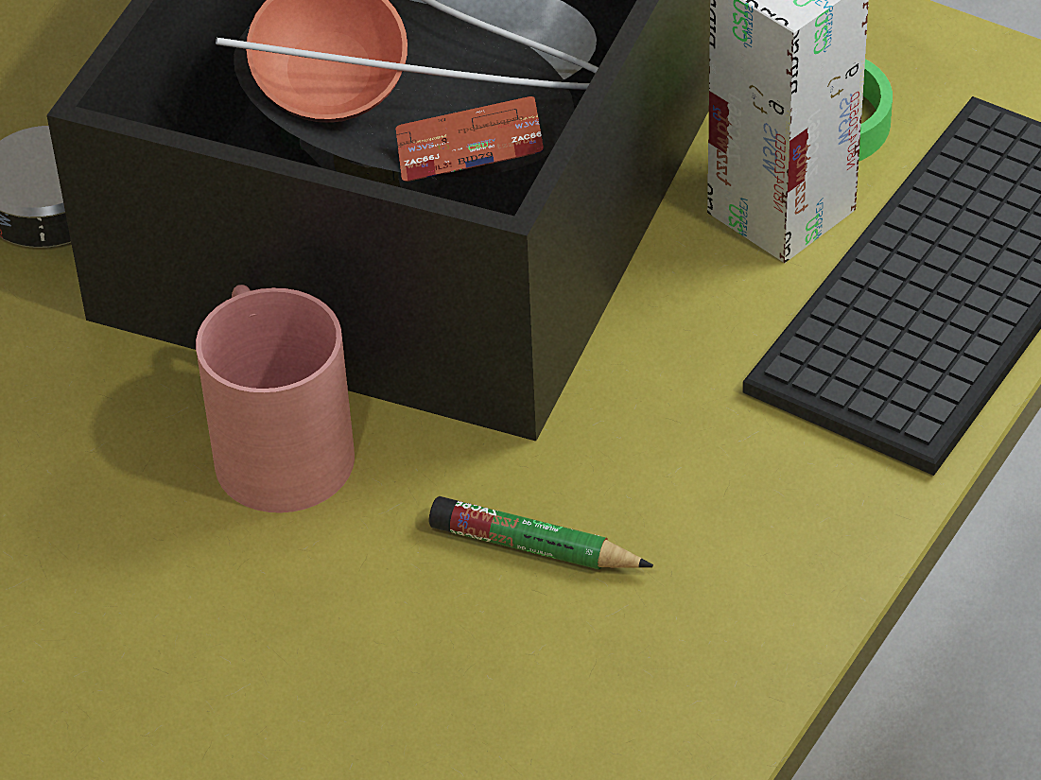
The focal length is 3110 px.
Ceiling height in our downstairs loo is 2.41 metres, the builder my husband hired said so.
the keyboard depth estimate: 1.92 metres
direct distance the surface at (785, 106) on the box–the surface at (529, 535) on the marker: 0.31 metres
